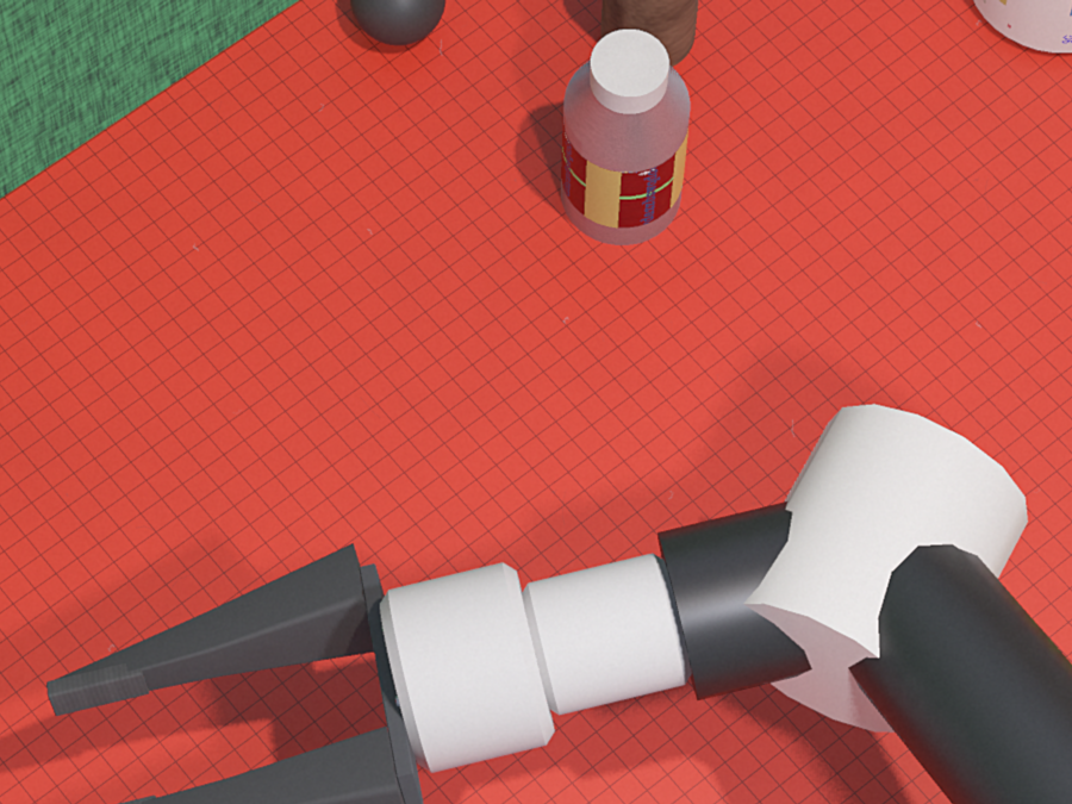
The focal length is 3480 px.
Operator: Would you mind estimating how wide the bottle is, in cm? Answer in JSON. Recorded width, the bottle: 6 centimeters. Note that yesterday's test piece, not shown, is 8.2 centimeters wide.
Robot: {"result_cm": 6}
